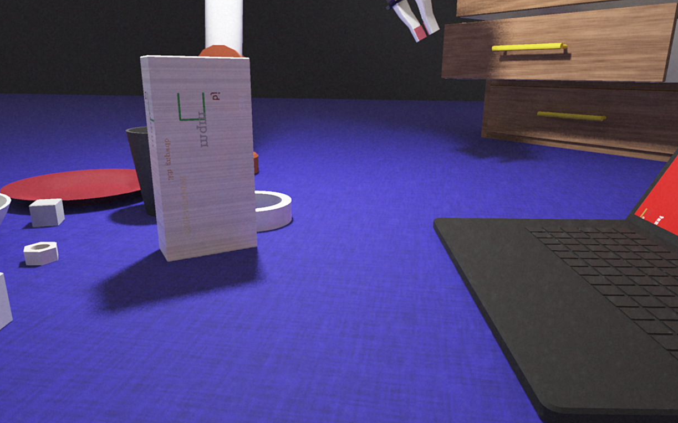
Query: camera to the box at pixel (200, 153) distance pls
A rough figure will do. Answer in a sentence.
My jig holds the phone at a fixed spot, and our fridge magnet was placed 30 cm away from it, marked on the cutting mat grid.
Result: The box at pixel (200, 153) has a depth from the camera of 45 cm.
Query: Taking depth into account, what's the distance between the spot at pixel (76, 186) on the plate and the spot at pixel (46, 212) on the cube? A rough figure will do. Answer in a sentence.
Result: Measured point to point, the spot at pixel (76, 186) on the plate and the spot at pixel (46, 212) on the cube are 19 cm apart.
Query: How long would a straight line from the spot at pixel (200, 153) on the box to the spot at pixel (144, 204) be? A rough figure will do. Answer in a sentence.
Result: In the real scene, the spot at pixel (200, 153) on the box and the spot at pixel (144, 204) are separated by 20 cm, point to point.
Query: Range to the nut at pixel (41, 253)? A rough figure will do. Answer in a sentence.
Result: In camera coordinates, the nut at pixel (41, 253) has a depth of 44 cm.
